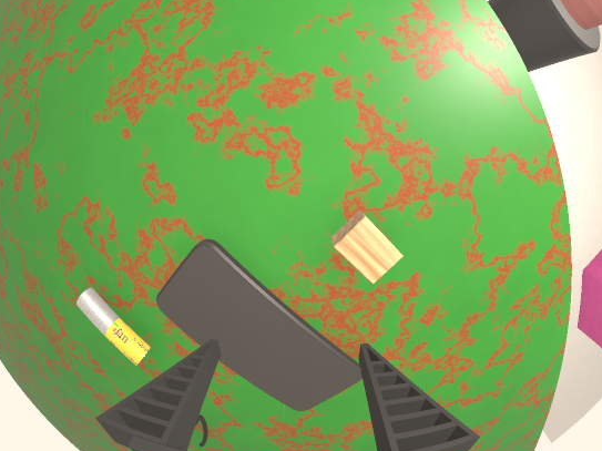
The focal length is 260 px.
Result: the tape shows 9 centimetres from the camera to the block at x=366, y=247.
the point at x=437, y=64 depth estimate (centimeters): 8
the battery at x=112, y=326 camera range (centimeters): 11
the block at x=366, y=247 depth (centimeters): 9
